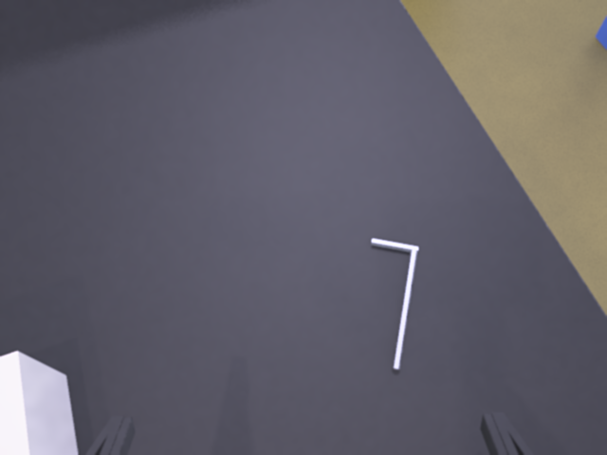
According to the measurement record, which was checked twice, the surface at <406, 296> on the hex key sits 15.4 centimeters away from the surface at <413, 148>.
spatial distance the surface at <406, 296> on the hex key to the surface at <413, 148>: 15.4 centimeters
